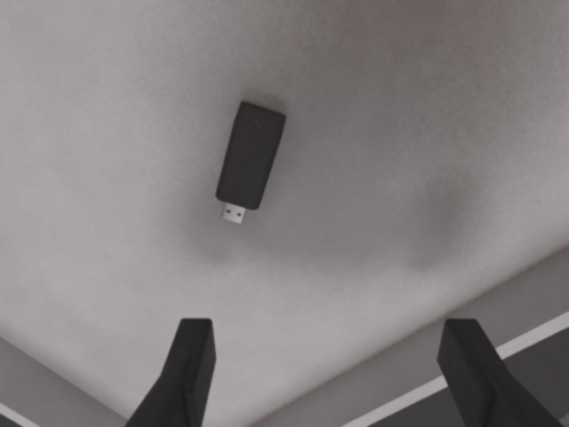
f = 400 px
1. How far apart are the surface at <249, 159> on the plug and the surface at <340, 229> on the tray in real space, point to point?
0.04 m.
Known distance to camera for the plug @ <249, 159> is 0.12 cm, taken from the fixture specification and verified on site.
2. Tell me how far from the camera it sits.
0.12 cm can't be right. It looks like about 0.122 m.
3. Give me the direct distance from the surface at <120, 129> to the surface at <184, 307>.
0.072 m.
